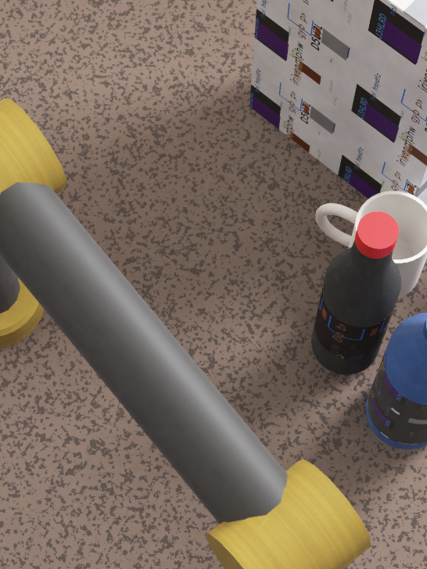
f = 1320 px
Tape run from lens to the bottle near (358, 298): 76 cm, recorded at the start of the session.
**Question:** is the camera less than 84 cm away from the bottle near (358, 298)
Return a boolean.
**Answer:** true

